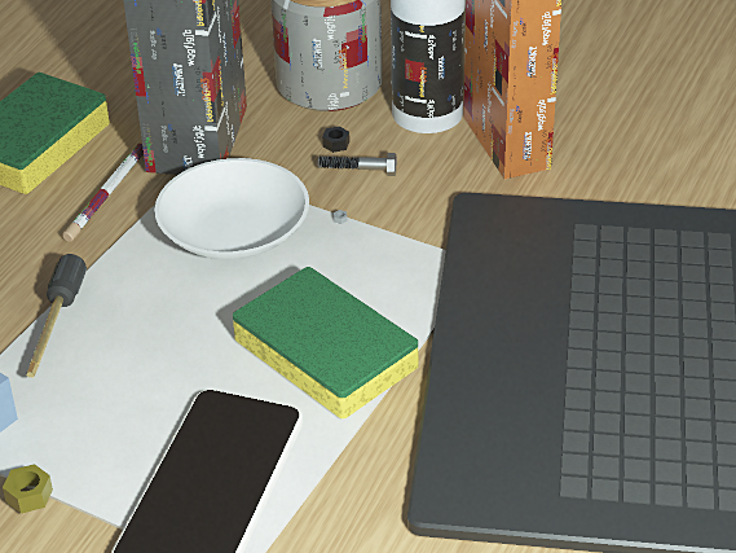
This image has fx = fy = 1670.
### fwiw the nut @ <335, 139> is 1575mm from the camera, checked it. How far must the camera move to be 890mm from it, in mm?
685mm

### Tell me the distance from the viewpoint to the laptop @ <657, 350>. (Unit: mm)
1344mm

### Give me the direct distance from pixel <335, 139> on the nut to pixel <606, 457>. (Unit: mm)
465mm

